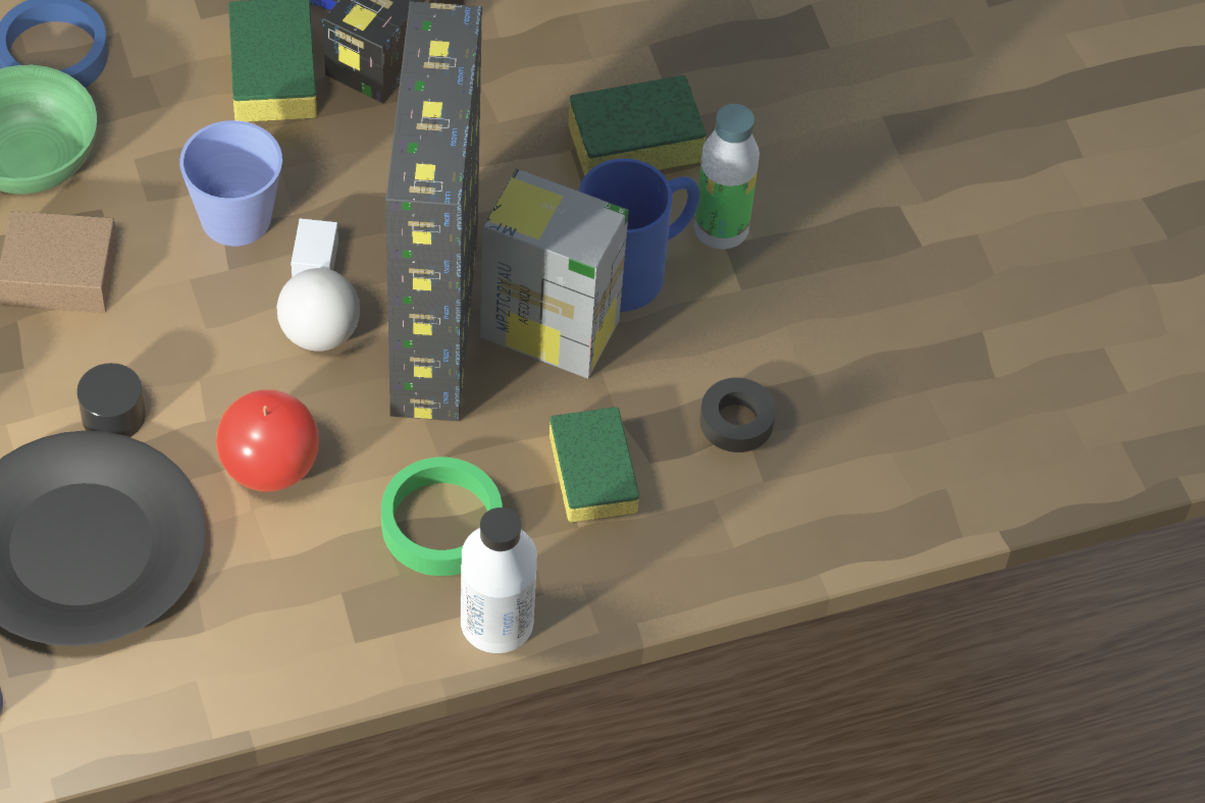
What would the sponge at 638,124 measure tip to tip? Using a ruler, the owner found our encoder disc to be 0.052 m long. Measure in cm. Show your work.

Depth ≈ 260.7 cm
Edge pixels: (573, 139), (699, 117)
Size in the image = sqrt((699 - 573)^2 + (139 - 117)^2) = 128 px
Focal length ≈ 3110 px
Actual size = depth * size in the image / focal length = 260.7 * 128 / 3110 = 10.7 cm
